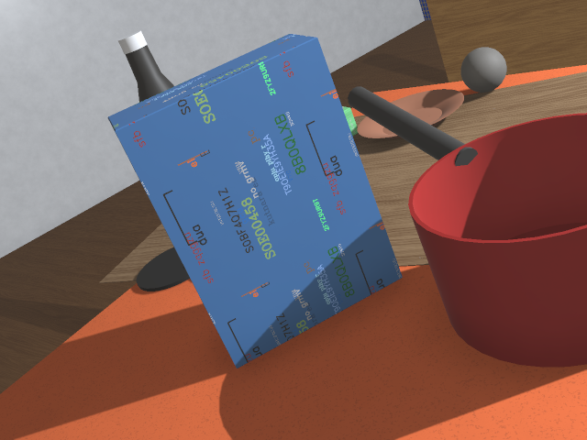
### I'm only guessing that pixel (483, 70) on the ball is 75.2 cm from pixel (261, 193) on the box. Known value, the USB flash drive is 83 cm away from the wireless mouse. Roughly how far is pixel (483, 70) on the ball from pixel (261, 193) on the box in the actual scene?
45.8 cm

